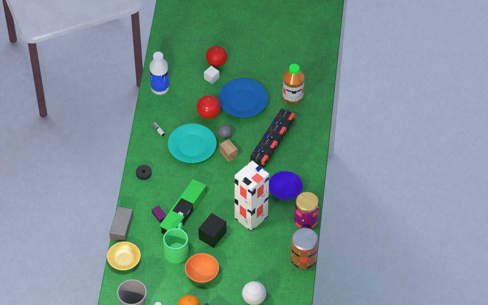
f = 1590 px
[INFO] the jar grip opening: 0.07 meters
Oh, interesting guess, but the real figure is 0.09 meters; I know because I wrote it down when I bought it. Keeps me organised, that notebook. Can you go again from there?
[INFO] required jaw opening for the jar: 0.09 meters
